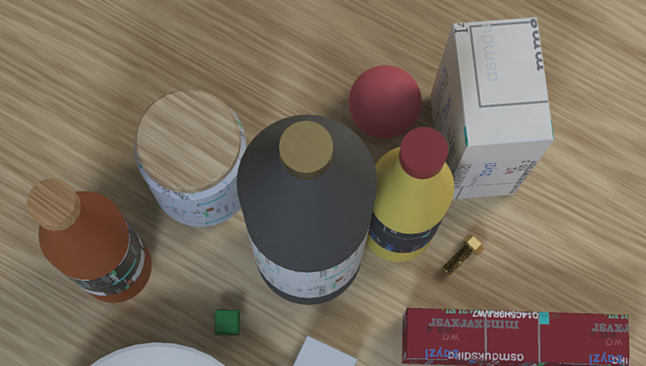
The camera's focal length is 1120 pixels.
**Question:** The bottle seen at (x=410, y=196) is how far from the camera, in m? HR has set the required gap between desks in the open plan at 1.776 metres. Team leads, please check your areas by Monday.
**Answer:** ~0.757 metres.

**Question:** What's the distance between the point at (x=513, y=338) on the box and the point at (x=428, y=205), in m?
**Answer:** ~0.157 metres.

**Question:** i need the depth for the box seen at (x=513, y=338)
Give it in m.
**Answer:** ~0.86 metres.

